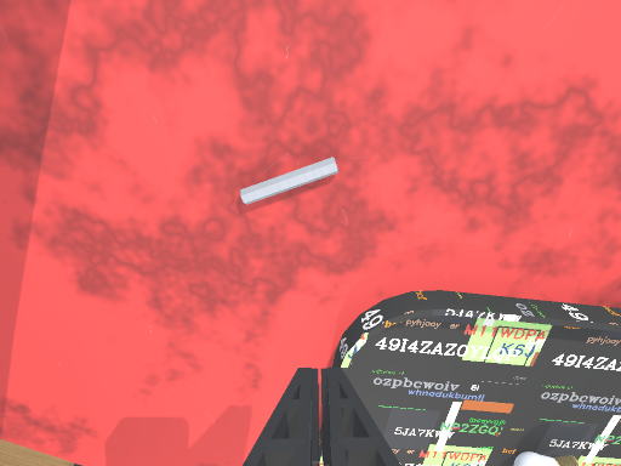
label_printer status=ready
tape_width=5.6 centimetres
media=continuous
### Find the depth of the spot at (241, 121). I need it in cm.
About 17.6 centimetres

